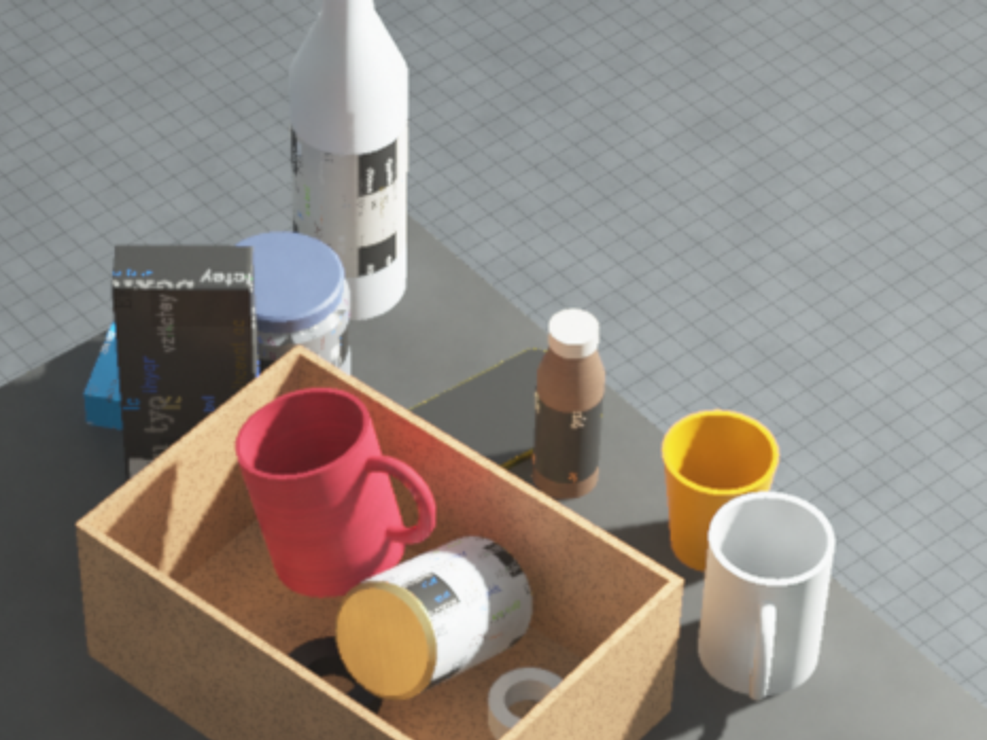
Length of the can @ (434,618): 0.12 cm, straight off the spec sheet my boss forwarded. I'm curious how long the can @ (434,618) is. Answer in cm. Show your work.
0.12 cm can't be right, so I'll go by the picture.
Distance from the camera ≈ 206.7 cm
Opposite edges: (344, 661), (522, 572)
Size in the image = √((522 - 344)² + (661 - 572)²) = 199 px
Focal length ≈ 3440 px
Physical size = distance from the camera · size in the image / focal length = 206.7 · 199 / 3440 = 12.0 cm
